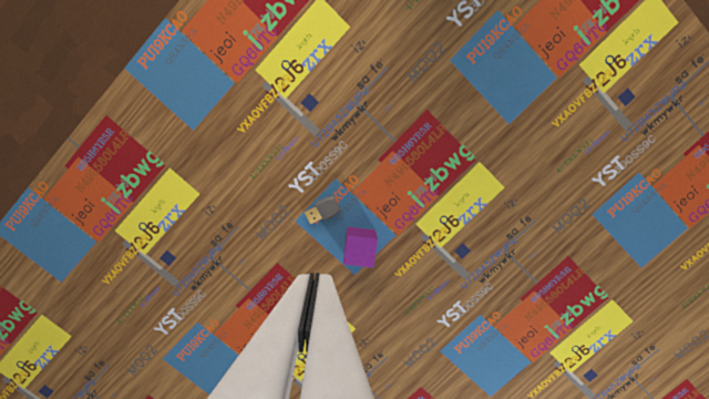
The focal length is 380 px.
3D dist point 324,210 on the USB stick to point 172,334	0.194 meters
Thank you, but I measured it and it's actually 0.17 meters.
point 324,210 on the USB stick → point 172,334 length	0.17 meters
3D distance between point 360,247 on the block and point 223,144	0.13 meters
